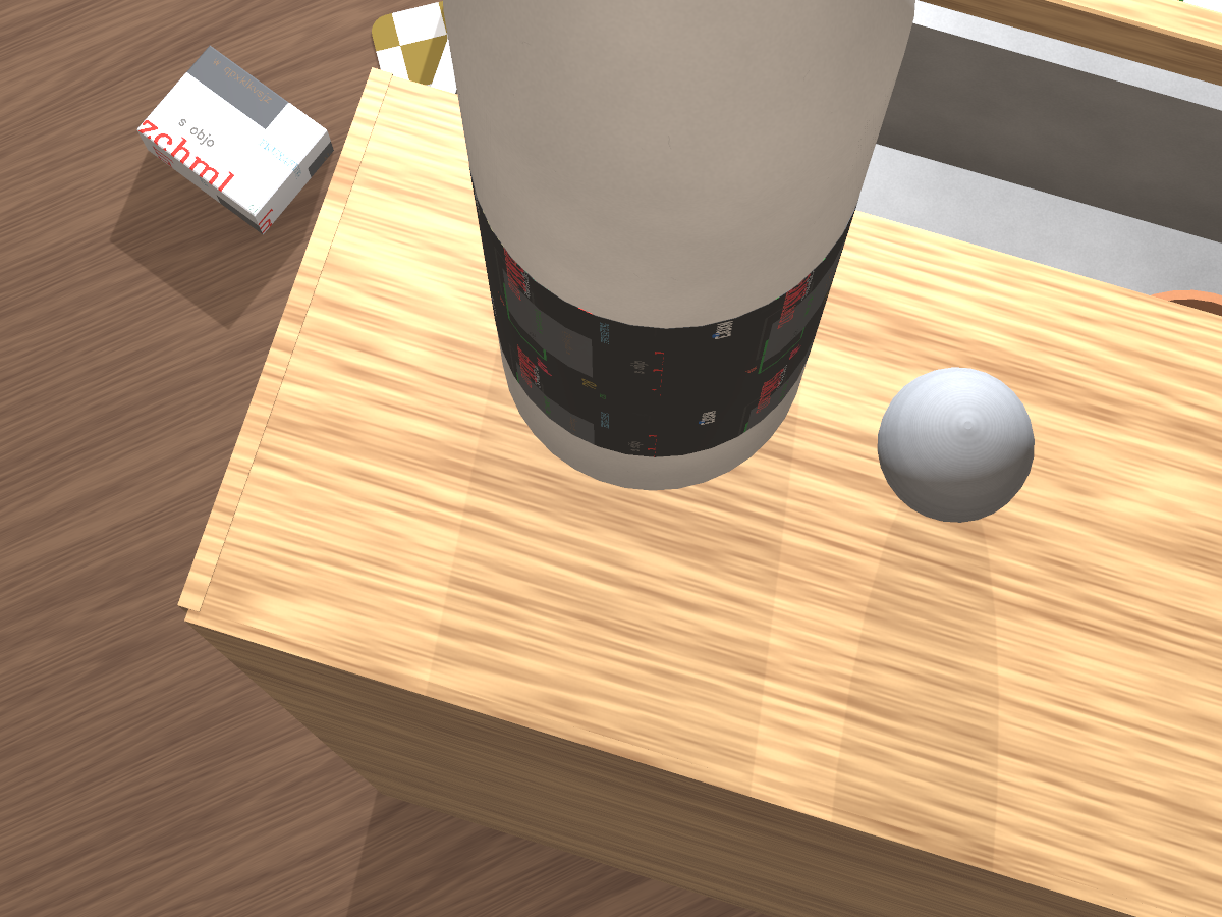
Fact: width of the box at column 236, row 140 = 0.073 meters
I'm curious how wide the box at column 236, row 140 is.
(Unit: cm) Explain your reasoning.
True size ≈ 7.3 cm, as given
No estimate is needed, so the answer is 7.3 cm.
